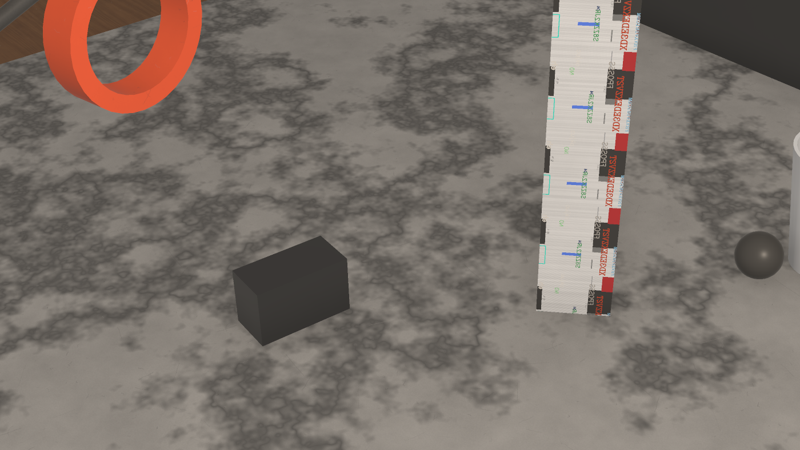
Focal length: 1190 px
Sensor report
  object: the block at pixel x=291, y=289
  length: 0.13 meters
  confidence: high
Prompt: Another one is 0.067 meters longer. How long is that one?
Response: Going by the figure you gave, it's 0.197 meters.

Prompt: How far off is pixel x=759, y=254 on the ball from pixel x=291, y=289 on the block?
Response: Straight line: 0.526 meters.

